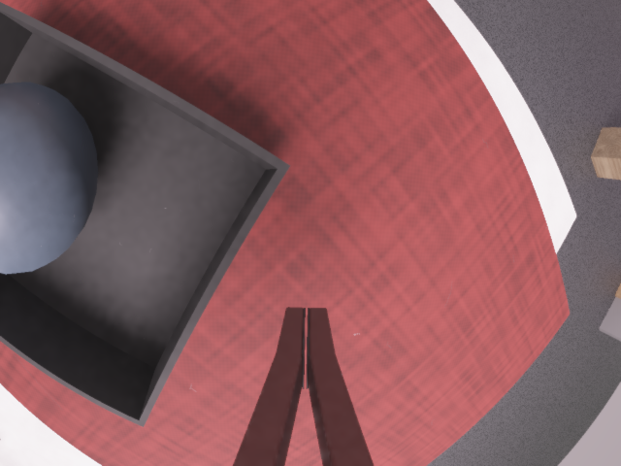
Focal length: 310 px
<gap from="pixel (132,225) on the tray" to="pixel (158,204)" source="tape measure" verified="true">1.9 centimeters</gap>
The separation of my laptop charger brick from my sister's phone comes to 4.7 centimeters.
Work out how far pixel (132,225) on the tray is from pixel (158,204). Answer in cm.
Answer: 1.9 cm
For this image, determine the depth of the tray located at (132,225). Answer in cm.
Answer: 14.6 cm
